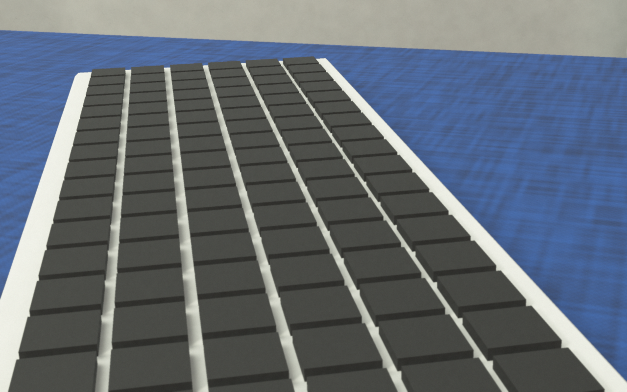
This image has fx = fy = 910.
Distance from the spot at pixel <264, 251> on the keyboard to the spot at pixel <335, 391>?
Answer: Roughly 75 mm in a straight line.
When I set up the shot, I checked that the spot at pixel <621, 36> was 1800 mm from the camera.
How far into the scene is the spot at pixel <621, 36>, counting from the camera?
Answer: Depth: 1800 mm.
